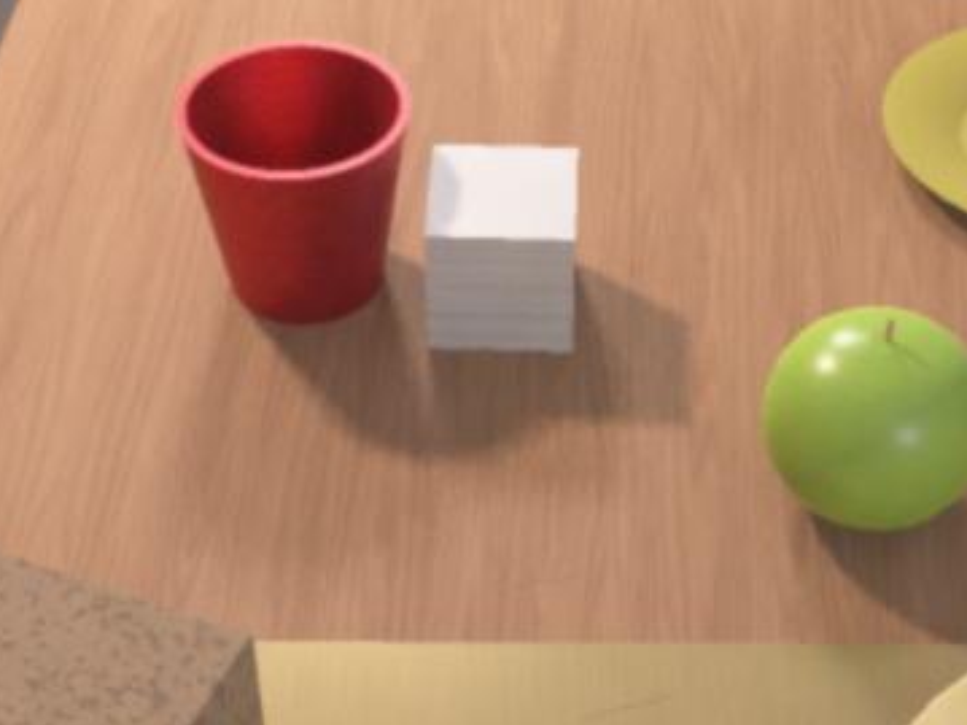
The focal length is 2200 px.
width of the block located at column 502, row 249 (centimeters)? Maybe 5.5 cm.
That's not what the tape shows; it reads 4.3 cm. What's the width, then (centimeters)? The answer is 4.3 cm.
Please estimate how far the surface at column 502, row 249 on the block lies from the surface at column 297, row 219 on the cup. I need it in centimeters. It comes to 6.1 cm.
